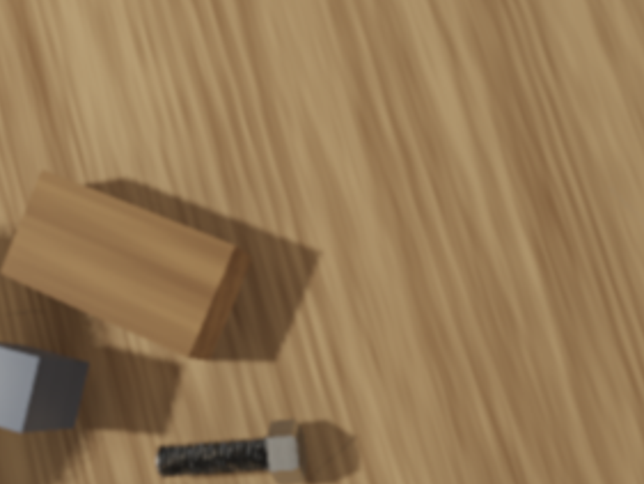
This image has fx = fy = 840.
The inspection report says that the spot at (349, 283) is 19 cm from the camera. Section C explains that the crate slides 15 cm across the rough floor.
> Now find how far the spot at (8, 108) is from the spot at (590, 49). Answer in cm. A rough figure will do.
14 cm
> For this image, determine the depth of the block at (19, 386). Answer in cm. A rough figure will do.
17 cm
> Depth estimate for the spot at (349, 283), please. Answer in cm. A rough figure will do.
19 cm
